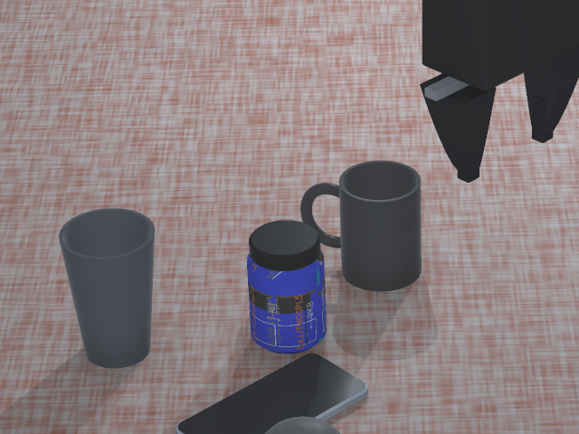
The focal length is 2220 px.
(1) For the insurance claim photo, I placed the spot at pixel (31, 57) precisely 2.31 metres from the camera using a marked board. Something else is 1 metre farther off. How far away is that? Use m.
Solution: 3.31
